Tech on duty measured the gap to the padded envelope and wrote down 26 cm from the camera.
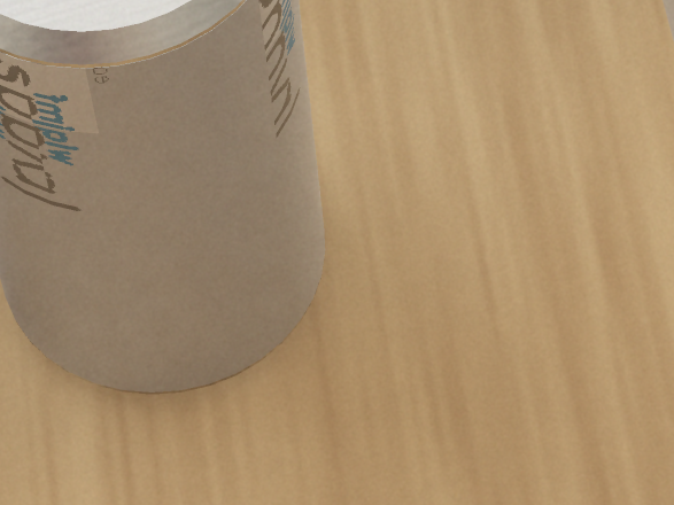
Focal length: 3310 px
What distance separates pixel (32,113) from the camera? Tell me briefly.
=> The camera is separated from pixel (32,113) by 57.4 cm.
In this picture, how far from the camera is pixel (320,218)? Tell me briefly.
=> The distance between the lens and pixel (320,218) is 65.7 cm.
